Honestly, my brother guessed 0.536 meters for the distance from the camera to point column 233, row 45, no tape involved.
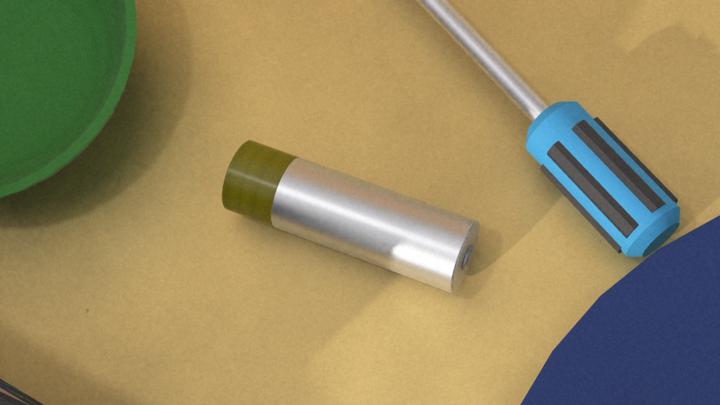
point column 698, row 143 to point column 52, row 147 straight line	0.188 meters.
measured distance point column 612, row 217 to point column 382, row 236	0.061 meters.
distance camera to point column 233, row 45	0.436 meters.
